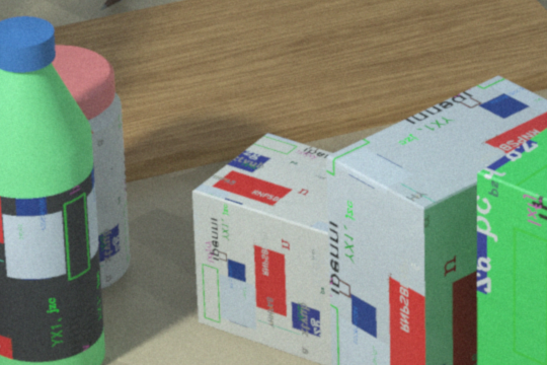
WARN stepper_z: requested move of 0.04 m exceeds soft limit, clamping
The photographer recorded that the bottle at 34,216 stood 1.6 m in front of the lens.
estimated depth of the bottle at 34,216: 1.6 m
